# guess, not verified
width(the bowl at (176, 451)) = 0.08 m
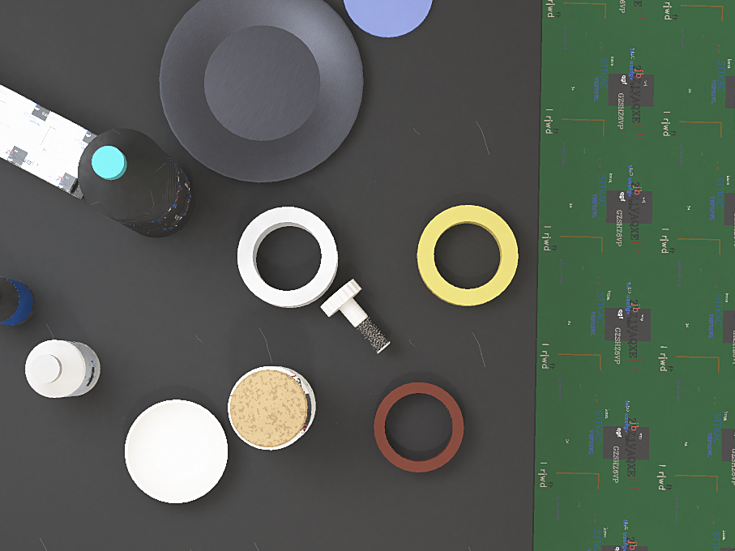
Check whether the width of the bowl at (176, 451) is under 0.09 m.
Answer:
nope
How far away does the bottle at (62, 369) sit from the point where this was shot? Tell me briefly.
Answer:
Roughly 1.61 m from the viewpoint.
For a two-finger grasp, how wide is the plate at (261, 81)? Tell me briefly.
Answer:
About 0.23 m across.
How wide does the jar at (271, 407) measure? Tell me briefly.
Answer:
Roughly 0.09 m.
